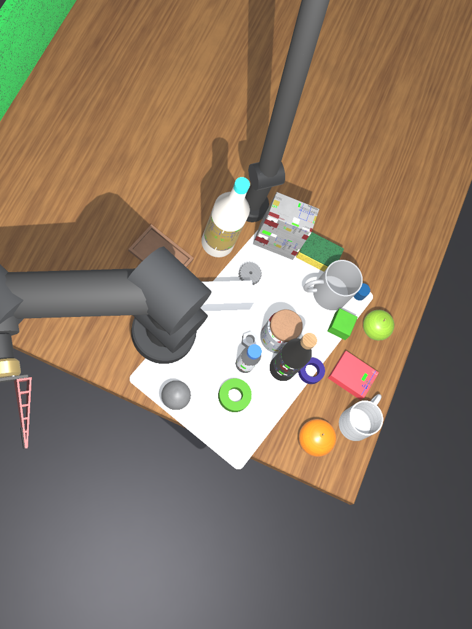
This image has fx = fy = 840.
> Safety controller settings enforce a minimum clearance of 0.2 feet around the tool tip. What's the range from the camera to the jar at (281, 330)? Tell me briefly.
Its depth is about 5.9 feet.
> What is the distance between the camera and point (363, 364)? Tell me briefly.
Roughly 6.2 feet.
